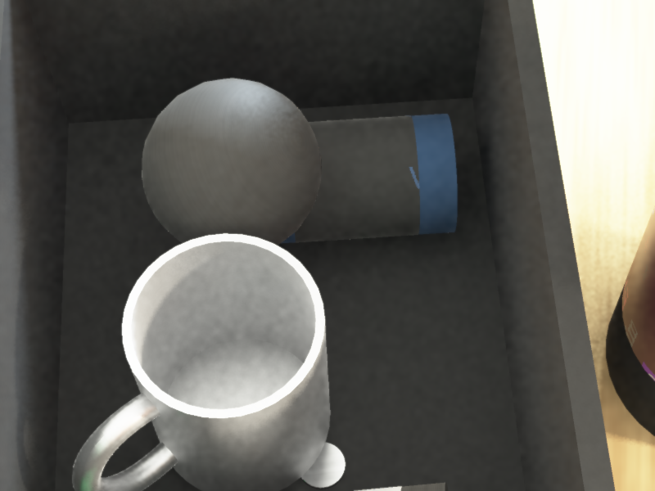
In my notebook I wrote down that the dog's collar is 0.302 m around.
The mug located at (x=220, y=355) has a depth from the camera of 0.537 m.
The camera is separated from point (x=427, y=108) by 0.598 m.
